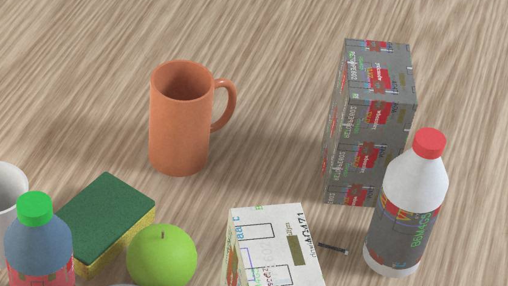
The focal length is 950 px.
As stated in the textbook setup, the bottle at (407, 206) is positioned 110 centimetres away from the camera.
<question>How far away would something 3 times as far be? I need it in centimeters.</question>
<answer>330 centimetres</answer>
